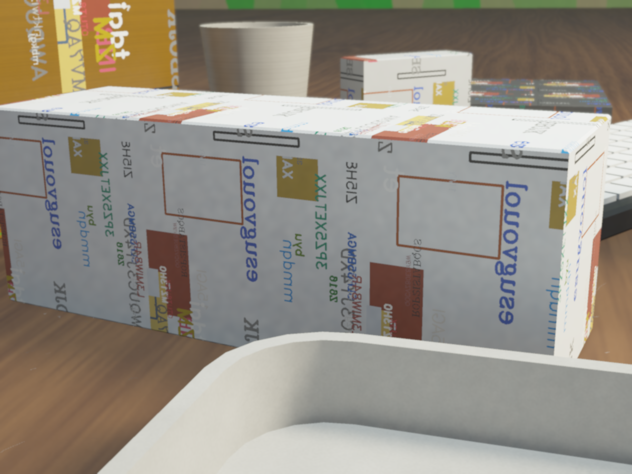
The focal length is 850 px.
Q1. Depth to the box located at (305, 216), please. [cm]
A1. 26.3 cm.

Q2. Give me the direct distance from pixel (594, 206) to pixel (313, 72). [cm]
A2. 91.4 cm.

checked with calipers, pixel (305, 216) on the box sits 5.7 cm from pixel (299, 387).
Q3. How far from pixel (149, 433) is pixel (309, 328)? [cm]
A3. 9.9 cm.

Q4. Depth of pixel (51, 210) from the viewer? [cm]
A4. 31 cm.

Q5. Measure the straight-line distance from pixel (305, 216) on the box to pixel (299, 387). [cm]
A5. 5.7 cm.

